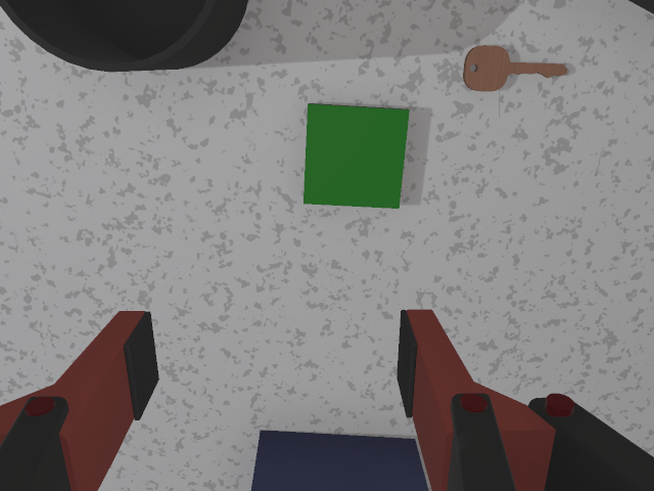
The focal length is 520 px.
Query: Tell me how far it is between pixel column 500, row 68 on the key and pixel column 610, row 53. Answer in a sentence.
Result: As the crow flies, pixel column 500, row 68 on the key to pixel column 610, row 53 is 0.059 metres.
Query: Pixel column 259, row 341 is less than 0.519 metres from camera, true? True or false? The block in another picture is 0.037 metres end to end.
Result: True.
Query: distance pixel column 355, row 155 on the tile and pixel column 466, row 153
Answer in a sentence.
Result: A string stretched from pixel column 355, row 155 on the tile to pixel column 466, row 153 would measure 0.063 metres.
